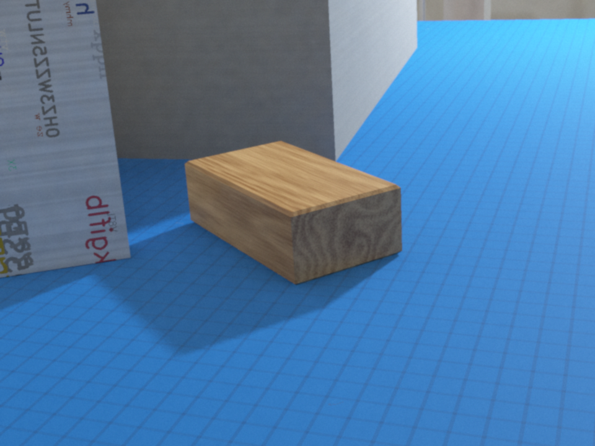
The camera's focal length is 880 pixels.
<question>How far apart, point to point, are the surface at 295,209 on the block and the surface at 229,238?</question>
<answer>62 mm</answer>
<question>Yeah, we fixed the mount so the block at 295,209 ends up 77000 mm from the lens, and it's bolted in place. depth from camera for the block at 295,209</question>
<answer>77000 mm can't be right. It looks like about 359 mm.</answer>
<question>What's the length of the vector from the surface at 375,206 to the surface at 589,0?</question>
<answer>3639 mm</answer>
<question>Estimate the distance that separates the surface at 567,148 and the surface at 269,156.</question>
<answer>201 mm</answer>
